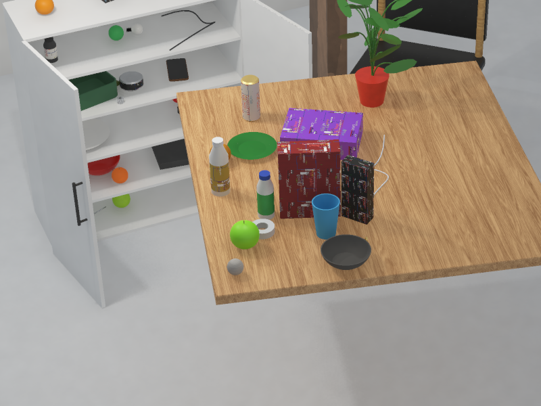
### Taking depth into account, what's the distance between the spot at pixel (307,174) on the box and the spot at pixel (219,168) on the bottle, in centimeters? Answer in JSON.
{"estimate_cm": 27}

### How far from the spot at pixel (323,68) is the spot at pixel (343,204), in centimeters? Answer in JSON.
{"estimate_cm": 187}

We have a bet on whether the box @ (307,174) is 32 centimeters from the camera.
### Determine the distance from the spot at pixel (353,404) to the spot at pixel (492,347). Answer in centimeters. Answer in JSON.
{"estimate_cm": 53}

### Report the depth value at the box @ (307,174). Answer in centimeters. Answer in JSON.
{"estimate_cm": 386}

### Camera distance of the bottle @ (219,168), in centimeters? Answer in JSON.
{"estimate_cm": 398}

